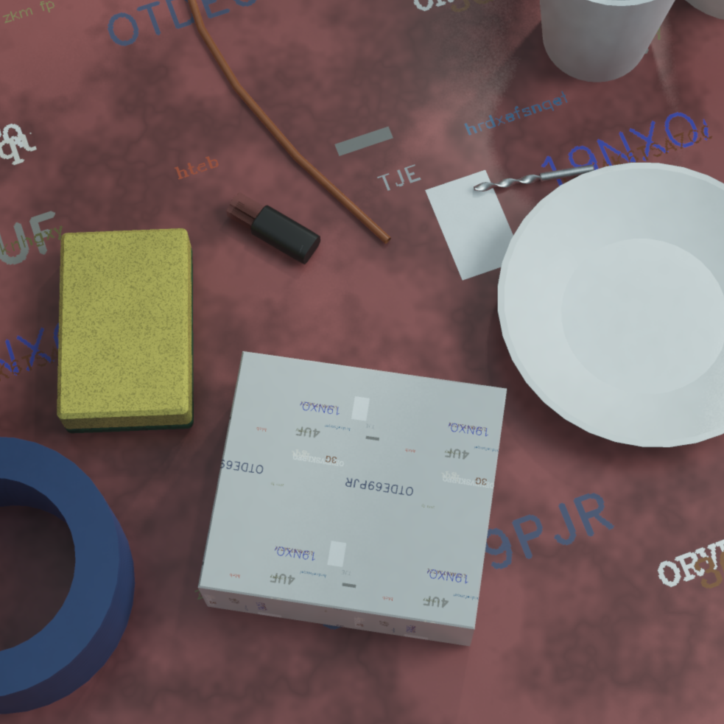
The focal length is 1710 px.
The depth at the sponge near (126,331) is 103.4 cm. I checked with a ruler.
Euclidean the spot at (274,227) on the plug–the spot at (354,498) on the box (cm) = 19.8
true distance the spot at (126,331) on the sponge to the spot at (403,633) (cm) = 24.5
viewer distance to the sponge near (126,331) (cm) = 103.4
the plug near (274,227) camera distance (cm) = 107.5
